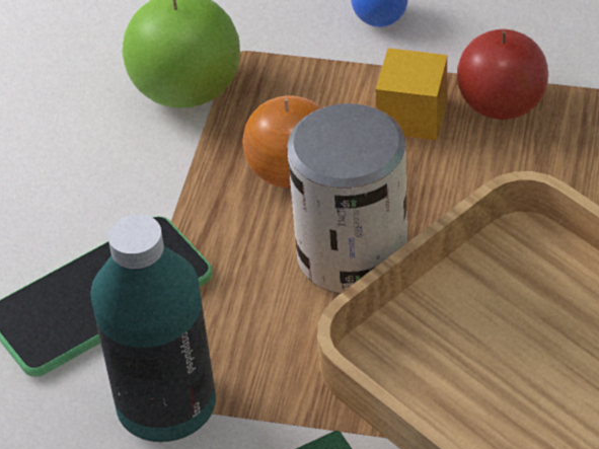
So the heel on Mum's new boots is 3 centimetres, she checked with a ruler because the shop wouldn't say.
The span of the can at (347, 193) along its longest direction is 12 centimetres.
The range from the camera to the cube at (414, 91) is 128 centimetres.
